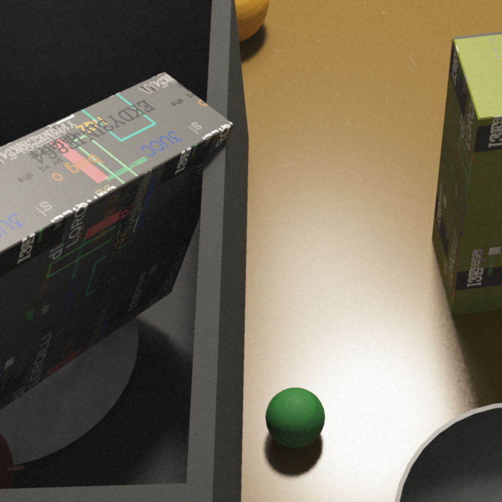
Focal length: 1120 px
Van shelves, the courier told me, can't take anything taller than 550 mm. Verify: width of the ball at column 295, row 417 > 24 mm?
yep
